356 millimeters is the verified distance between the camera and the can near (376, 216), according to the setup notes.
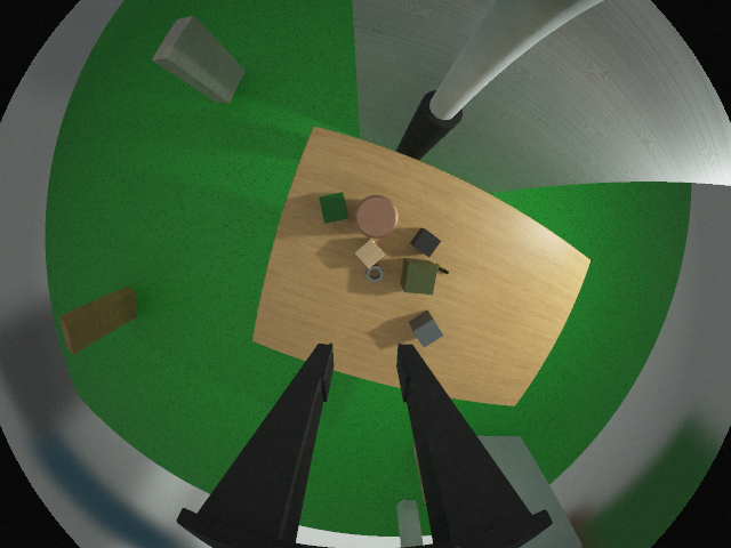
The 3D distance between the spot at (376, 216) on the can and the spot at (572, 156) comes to 651 millimeters.
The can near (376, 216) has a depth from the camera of 356 millimeters.
